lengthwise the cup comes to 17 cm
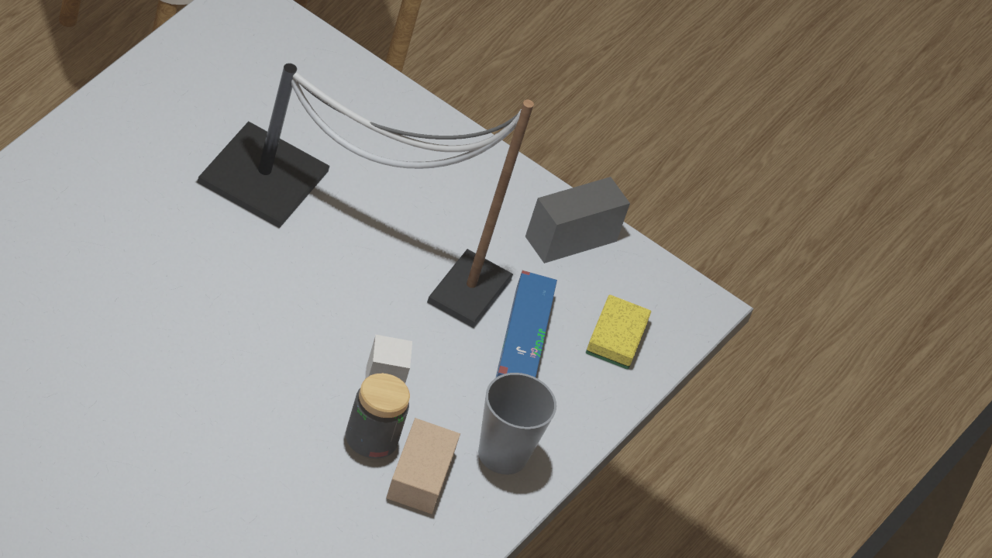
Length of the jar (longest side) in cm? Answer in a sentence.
It's 14cm long.
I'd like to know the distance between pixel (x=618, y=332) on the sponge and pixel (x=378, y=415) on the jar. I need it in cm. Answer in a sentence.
I get 56cm.
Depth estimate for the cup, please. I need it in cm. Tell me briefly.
680cm.
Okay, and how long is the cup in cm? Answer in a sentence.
It's 17cm, as stated.
